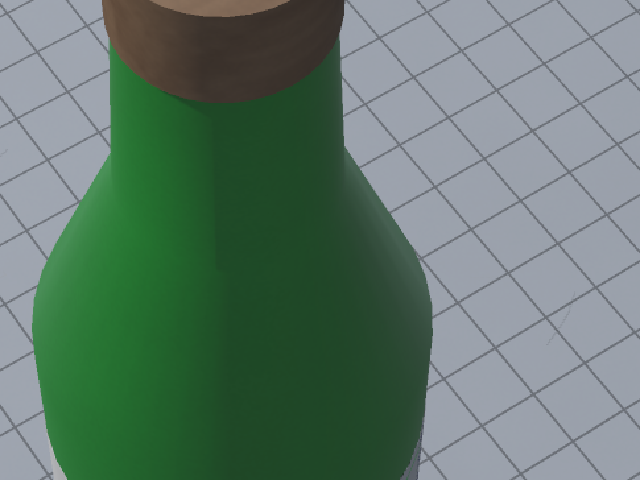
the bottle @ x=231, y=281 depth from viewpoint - 13.1 inches
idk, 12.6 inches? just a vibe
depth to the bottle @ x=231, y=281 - 13.1 inches
